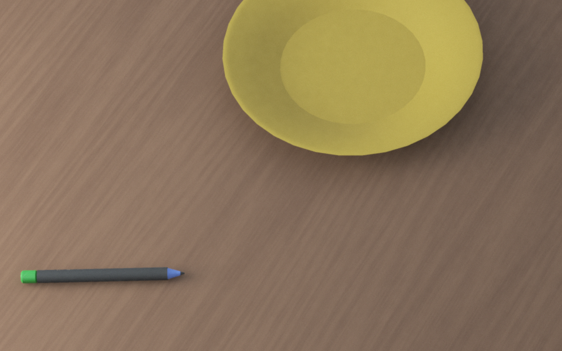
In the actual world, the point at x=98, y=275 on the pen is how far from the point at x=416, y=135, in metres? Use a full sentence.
The distance from the point at x=98, y=275 on the pen to the point at x=416, y=135 is 0.22m.
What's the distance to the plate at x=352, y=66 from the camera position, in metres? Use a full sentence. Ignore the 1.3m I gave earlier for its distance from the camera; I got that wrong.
The plate at x=352, y=66 has a depth from the camera of 1.39m.
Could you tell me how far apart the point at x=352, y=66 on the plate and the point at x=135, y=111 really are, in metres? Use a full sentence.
The straight-line distance between the point at x=352, y=66 on the plate and the point at x=135, y=111 is 0.15m.
